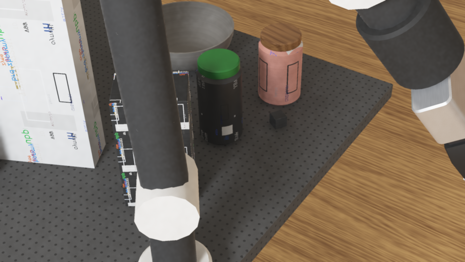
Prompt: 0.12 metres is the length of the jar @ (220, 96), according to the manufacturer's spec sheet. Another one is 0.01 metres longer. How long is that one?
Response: It works out to 0.13 metres.

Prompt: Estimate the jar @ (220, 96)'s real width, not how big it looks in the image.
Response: 0.053 metres

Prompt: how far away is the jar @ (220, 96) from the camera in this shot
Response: 0.812 metres.

